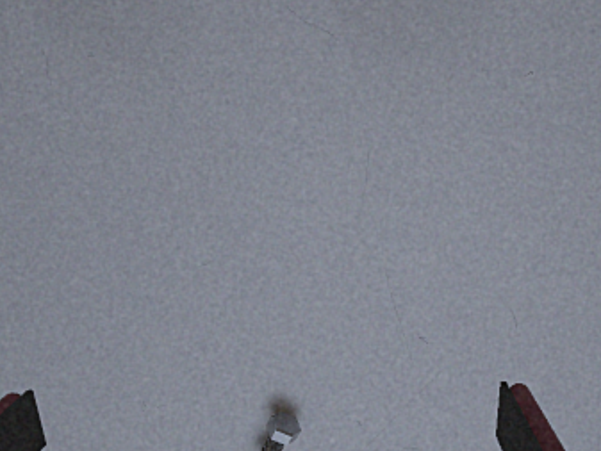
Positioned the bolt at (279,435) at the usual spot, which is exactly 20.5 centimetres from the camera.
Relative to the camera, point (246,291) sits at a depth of 20.2 centimetres.
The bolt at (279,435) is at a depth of 20.5 centimetres.
